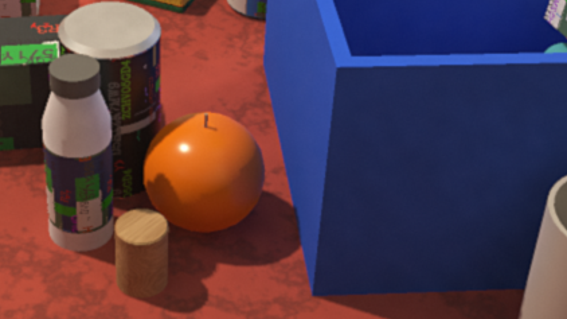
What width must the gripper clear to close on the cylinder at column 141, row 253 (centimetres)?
3.1 centimeters

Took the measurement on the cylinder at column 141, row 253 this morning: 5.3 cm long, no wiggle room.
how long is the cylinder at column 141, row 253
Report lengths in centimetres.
5.3 centimeters

